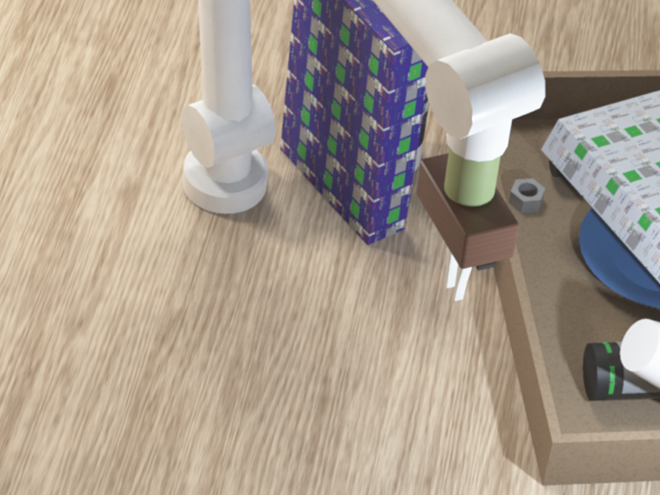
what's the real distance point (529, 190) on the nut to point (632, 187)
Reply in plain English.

About 0.21 m.

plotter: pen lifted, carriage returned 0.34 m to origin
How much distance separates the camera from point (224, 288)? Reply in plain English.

Roughly 2.61 m from the viewpoint.

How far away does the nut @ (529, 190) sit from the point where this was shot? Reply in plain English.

It's about 2.75 m away.

